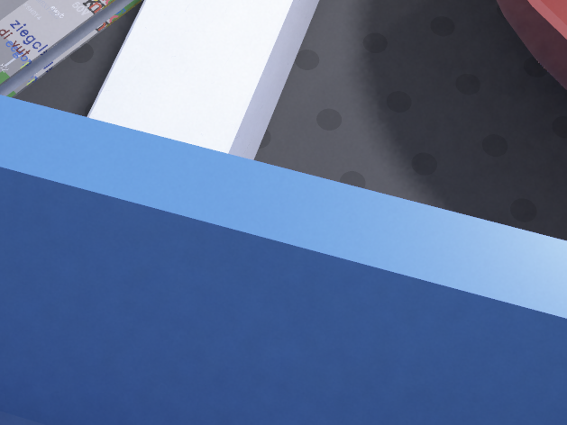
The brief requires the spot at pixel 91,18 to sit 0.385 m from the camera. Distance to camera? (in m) I'd estimate 0.332 m.
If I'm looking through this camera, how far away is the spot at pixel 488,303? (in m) It's roughly 0.121 m from the lens.
